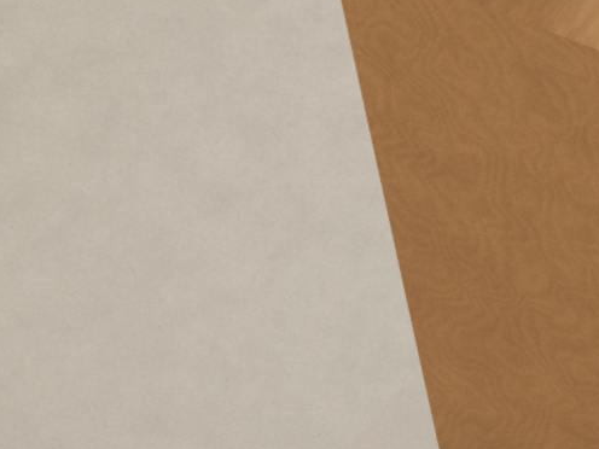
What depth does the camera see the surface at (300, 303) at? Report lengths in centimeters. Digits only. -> 335
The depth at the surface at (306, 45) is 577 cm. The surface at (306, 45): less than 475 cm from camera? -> No.
